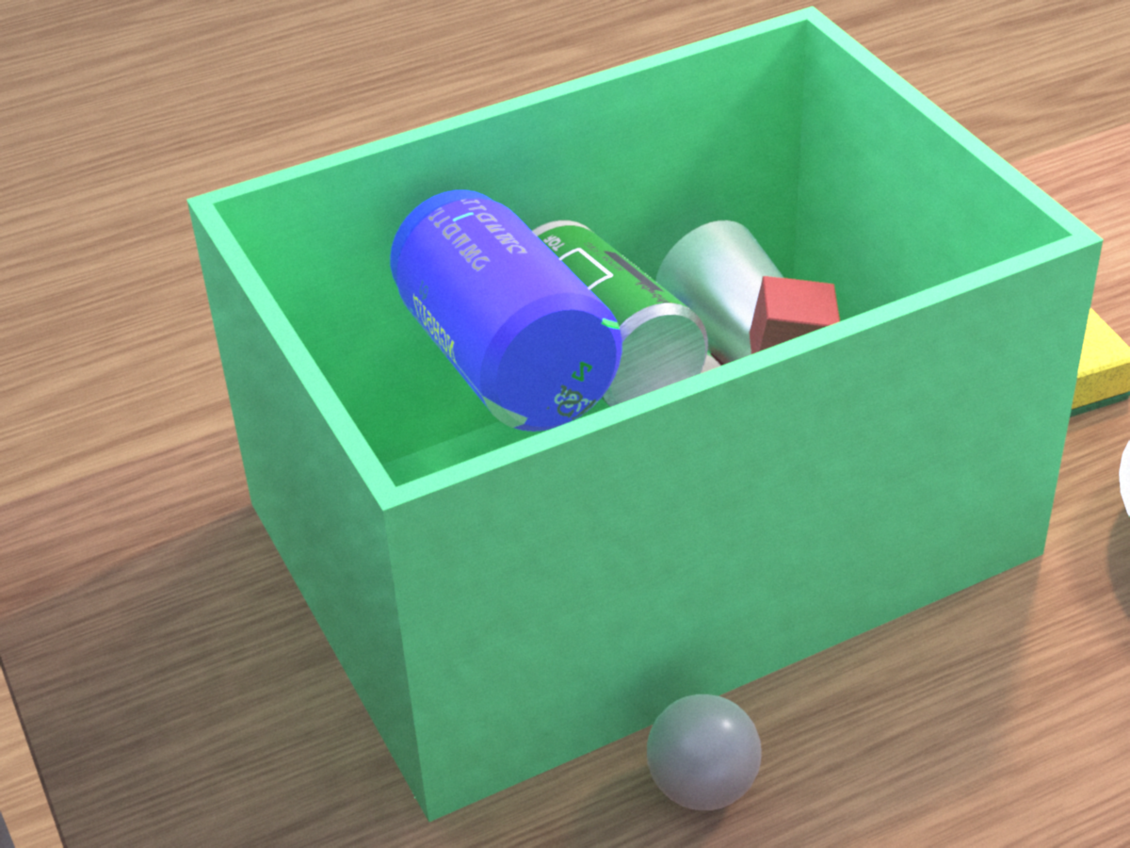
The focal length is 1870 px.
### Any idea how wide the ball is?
0.055 m

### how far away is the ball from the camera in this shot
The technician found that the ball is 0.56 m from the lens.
0.56 m

